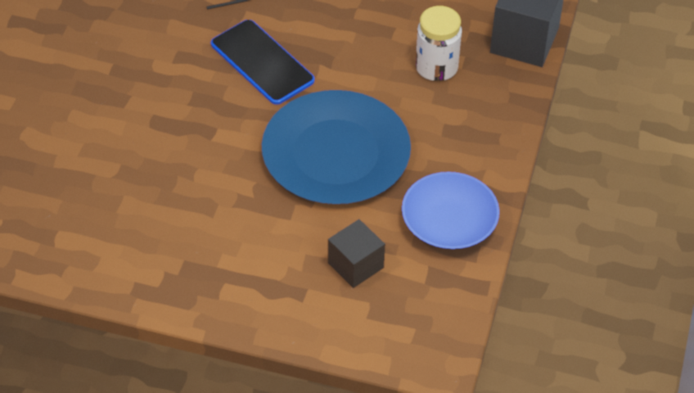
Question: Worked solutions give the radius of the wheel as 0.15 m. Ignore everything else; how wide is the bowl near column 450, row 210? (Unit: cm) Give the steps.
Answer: Distance from the camera ≈ 221.8 cm
Edge pixels: (403, 210), (498, 210)
Size in the image = 498 − 403 = 95 px
Focal length ≈ 1710 px
Actual size = distance from the camera × size in the image / focal length = 221.8 × 95 / 1710 = 12.3 cm
